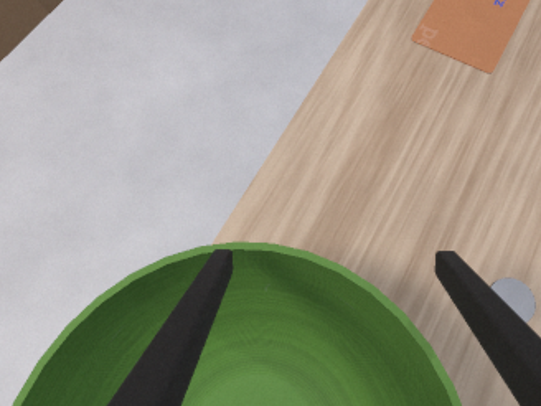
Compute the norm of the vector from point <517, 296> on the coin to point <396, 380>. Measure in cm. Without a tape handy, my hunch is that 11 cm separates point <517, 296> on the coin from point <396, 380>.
7.9
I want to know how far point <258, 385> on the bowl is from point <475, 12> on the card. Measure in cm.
25.1
